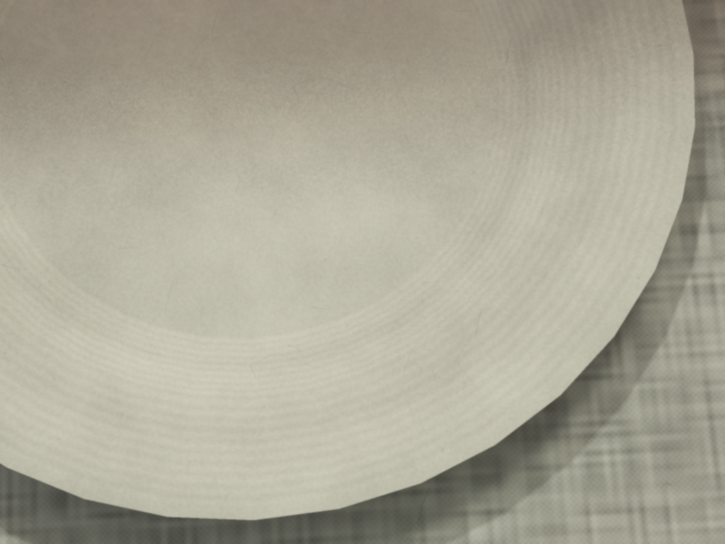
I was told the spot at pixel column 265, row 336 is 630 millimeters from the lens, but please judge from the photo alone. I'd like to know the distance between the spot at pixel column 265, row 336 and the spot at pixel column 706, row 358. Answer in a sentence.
A straight line from the spot at pixel column 265, row 336 to the spot at pixel column 706, row 358 would be 105 millimeters long.
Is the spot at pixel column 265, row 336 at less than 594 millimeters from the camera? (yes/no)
yes
